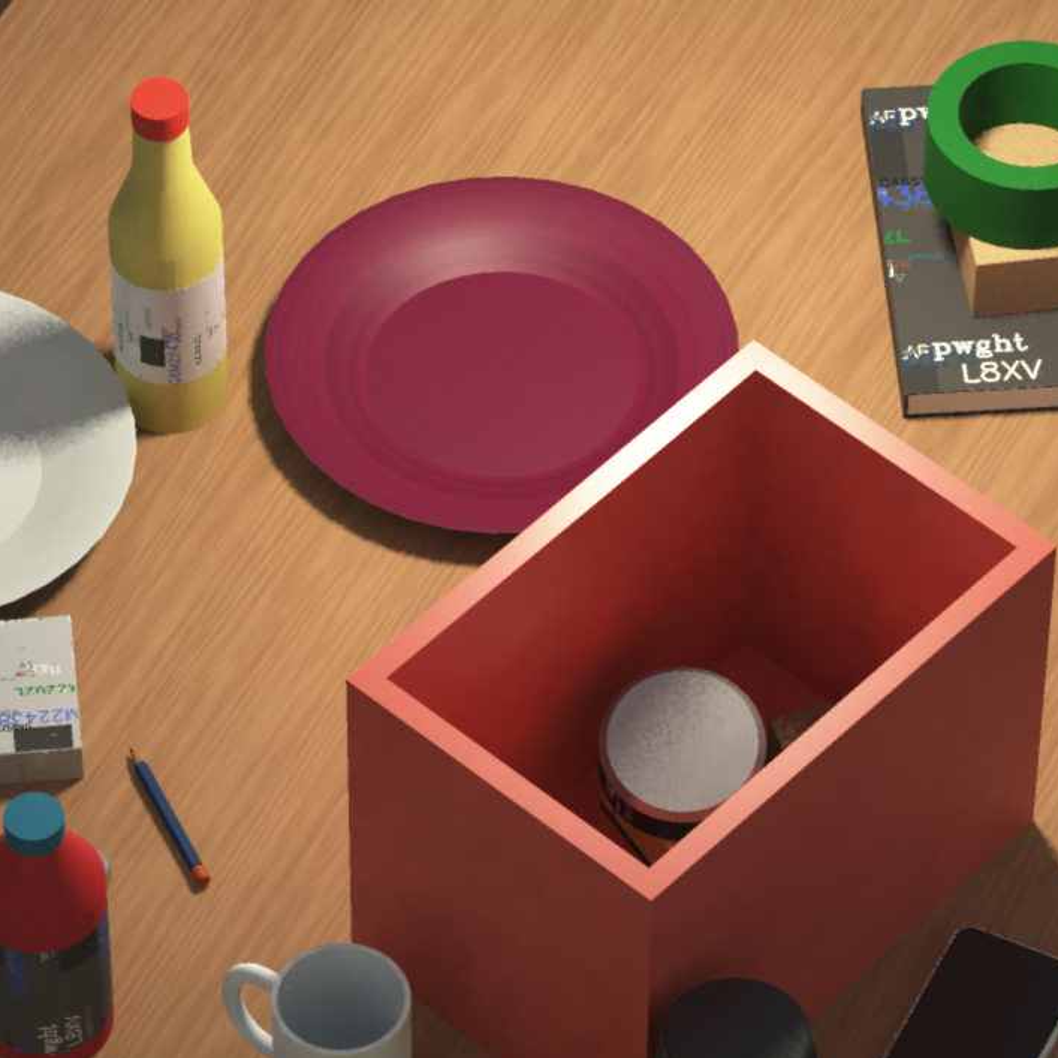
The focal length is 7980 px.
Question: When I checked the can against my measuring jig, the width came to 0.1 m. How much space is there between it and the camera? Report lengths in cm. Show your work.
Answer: Actual size ~ 10.0 cm (as stated)
Opposite edges: (609, 802), (739, 688)
Size in pixels = sqrt((739 - 609)**2 + (802 - 688)**2) = 173 px
Distance from the camera = focal length * actual size / size in pixels = 7980 * 10.0 / 173 = 461.3 cm
